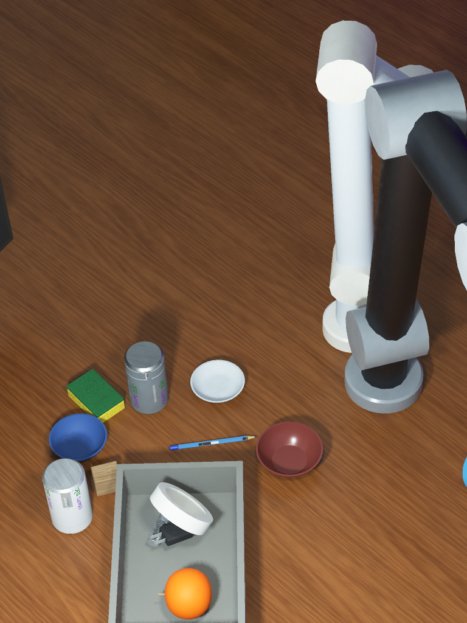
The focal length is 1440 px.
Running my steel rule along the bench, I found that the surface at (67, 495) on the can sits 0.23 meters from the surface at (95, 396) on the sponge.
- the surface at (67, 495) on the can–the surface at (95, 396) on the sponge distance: 0.23 meters
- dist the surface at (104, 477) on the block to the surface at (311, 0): 1.15 meters
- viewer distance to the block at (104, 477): 1.97 meters
